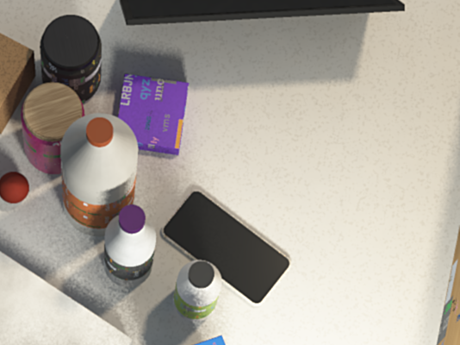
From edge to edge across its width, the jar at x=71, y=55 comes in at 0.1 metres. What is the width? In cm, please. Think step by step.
Actual span = 10.0 cm (from the question)
Answer: 10.0 cm
